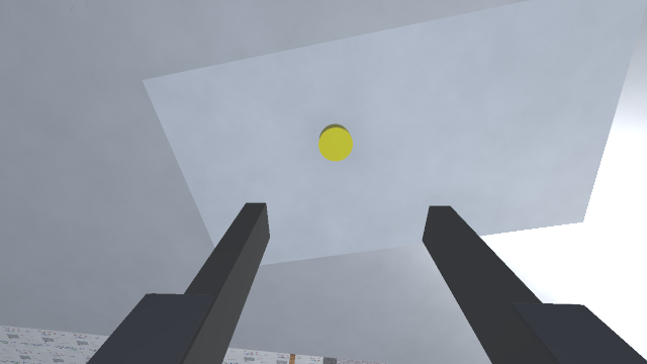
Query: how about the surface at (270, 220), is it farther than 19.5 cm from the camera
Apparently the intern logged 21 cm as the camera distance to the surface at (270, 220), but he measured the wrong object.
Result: yes
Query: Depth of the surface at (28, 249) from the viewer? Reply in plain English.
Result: The z-distance from the camera to the surface at (28, 249) is 29.6 cm.
